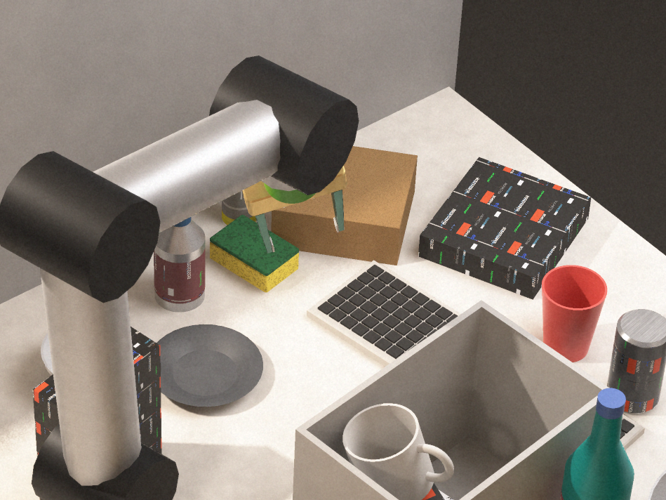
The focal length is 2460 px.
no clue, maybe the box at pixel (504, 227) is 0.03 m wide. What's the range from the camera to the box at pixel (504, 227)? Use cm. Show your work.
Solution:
Physical size ~ 17.2 cm
Edge pixels: (443, 203), (566, 250)
Apparent size = sqrt((566 - 443)**2 + (250 - 203)**2) = 132 px
Distance from the camera = focal length * physical size / apparent size = 2460 * 17.2 / 132 = 320.5 cm
